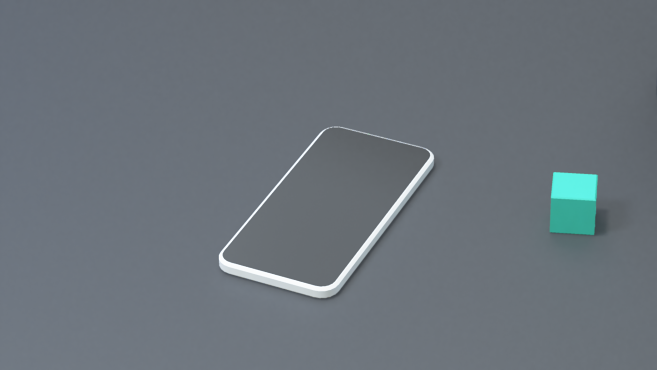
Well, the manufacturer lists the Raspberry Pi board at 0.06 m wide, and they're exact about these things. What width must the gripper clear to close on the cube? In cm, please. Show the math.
Depth ≈ 156.7 cm
Edges: (551, 202), (595, 205)
Size in pixels = √((595 − 551)² + (205 − 202)²) = 44 px
Focal length ≈ 2640 px
True size = depth × size in pixels ÷ focal length = 156.7 × 44 ÷ 2640 = 2.6 cm
